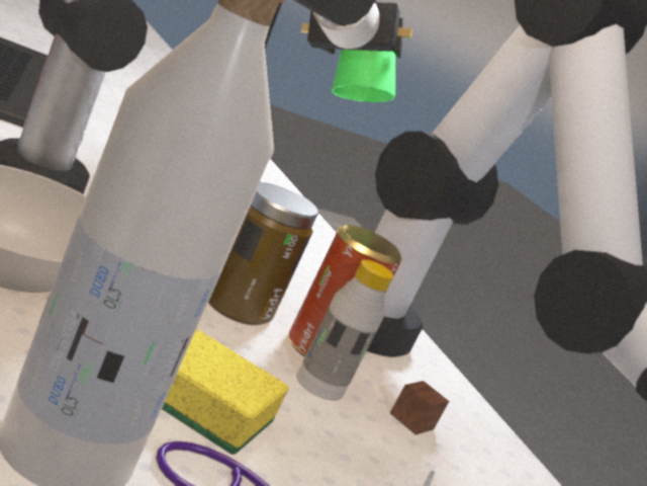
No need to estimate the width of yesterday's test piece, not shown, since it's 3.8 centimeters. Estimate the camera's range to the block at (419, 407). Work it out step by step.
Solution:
Actual size ≈ 4.2 cm
Opposite edges: (400, 392), (437, 421)
Size in the image = √((437 - 400)² + (421 - 392)²) = 47 px
Focal length ≈ 910 px
Distance = focal length × actual size / size in the image = 910 × 4.2 / 47 = 81.3 cm
